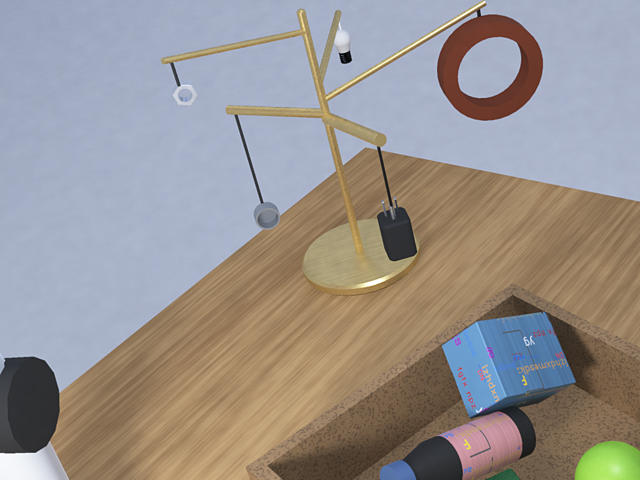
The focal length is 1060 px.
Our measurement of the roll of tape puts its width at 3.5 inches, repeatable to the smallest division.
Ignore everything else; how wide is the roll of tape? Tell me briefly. 3.5 inches
